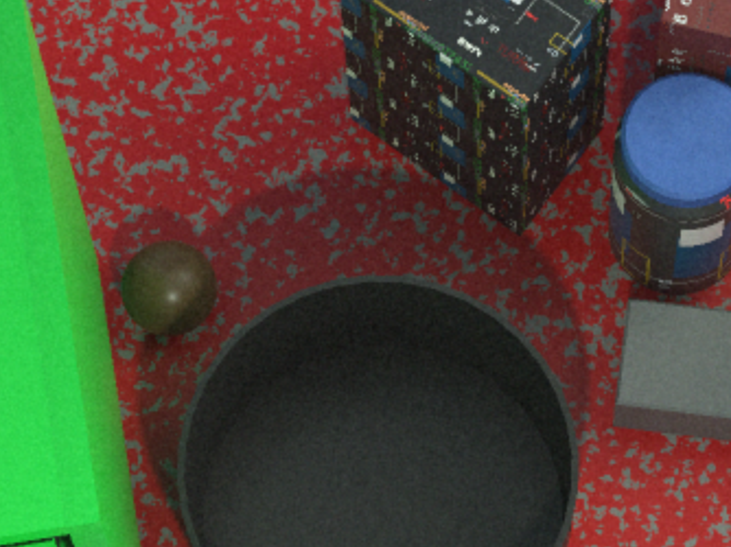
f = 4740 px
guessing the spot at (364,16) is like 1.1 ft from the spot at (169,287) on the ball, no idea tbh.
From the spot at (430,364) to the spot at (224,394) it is 0.3 ft.
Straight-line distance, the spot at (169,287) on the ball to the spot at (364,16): 0.6 ft.
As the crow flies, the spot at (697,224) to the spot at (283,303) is 0.6 ft.
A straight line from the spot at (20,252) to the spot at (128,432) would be 1.2 ft long.
